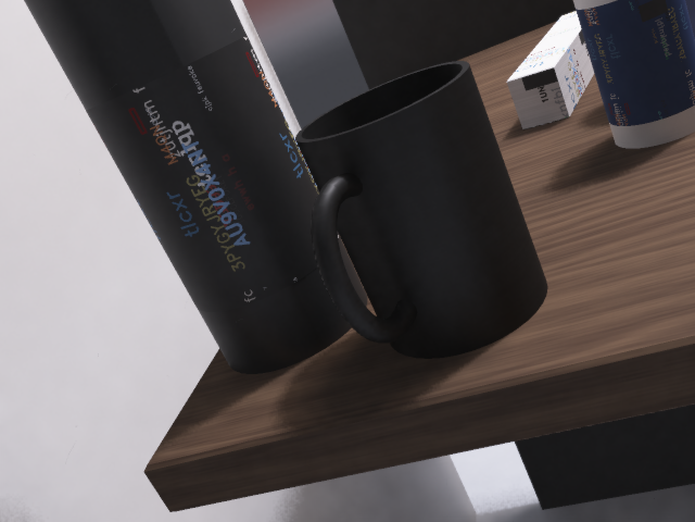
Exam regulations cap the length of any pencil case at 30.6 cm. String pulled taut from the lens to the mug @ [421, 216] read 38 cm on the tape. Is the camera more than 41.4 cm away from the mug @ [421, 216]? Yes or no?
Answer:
no
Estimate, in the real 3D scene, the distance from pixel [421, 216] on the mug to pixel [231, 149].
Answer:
13.3 cm
